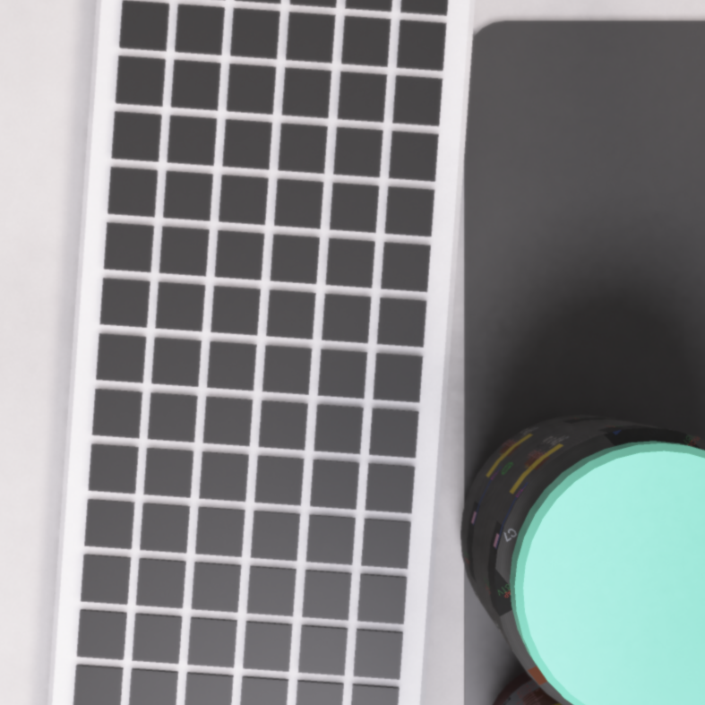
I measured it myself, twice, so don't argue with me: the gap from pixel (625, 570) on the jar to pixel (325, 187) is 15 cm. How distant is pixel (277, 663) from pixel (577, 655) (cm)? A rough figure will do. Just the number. 12
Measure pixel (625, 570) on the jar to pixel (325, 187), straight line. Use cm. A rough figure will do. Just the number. 15
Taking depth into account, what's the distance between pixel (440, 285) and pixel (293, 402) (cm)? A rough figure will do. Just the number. 5
